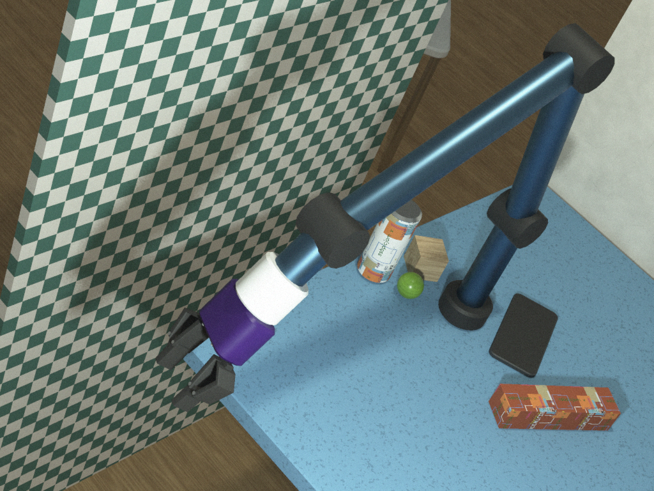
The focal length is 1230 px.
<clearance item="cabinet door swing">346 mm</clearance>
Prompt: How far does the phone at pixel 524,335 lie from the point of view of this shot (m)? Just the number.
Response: 1.83

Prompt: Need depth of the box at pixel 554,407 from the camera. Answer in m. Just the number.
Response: 1.69

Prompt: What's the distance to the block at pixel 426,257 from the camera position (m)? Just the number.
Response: 1.82

